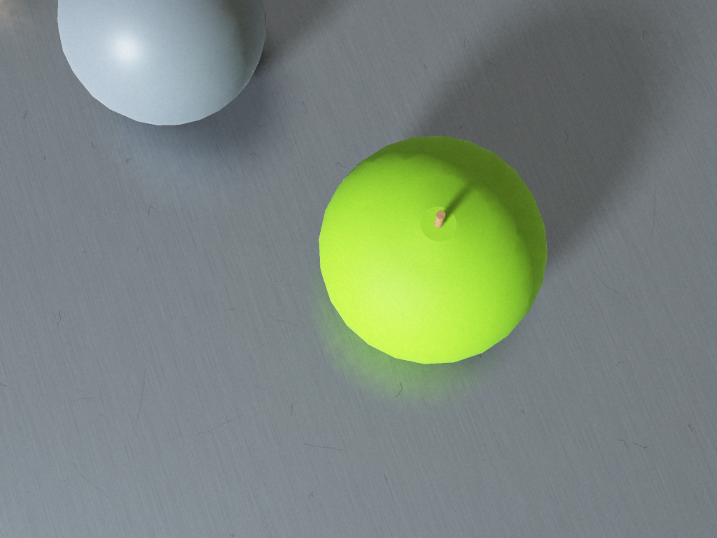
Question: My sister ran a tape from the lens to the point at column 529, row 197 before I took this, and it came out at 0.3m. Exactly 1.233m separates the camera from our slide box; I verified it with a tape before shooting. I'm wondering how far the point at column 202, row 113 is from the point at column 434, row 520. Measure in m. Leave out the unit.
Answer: 0.144

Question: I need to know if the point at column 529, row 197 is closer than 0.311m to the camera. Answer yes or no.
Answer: yes

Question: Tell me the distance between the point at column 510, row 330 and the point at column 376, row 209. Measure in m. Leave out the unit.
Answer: 0.053

